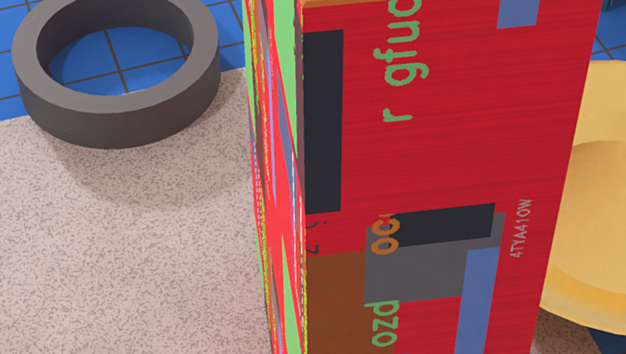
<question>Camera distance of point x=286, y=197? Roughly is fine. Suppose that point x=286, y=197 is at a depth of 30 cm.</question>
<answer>30 cm</answer>
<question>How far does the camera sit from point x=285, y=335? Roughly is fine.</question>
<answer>About 37 cm</answer>
